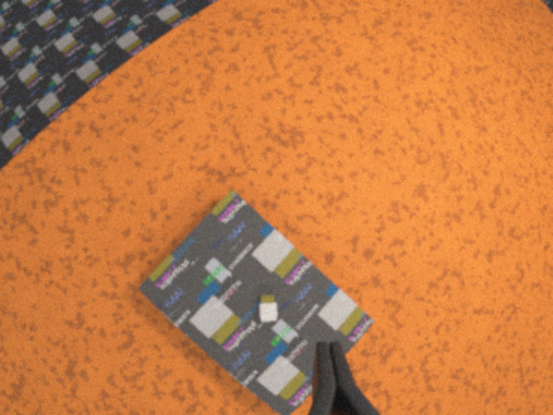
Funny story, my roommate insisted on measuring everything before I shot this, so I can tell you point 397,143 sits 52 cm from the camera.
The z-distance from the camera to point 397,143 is 52 cm.
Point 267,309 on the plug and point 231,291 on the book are 4.7 cm apart.
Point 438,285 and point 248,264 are 27.2 cm apart.
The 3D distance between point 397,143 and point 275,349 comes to 32.8 cm.
